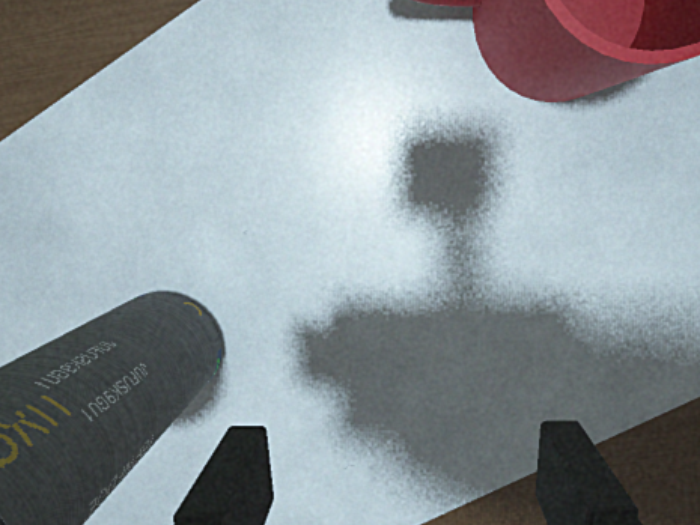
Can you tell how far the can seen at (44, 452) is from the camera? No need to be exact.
13 cm.
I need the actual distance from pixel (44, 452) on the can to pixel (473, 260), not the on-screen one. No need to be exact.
17 cm.
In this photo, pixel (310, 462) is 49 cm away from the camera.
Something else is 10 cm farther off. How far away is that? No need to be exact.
59 cm.
